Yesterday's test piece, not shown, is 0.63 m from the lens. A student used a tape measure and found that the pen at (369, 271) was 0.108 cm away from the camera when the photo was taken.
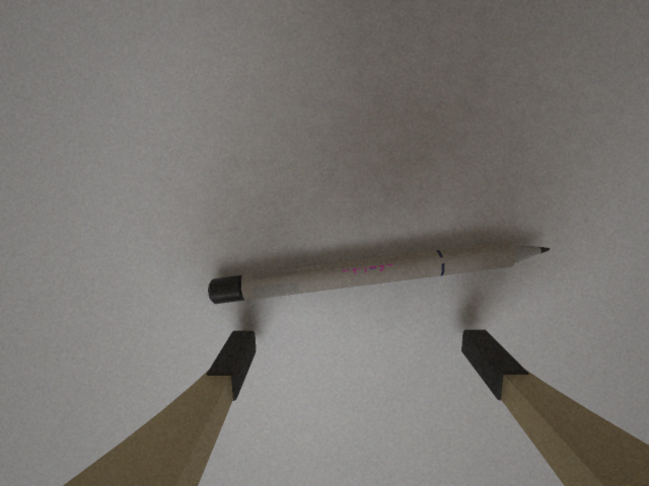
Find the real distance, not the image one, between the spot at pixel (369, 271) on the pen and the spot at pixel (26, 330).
0.131 m
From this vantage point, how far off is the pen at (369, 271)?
I think there's been a mix-up: it looks like 0.108 m, not 0.108 cm.
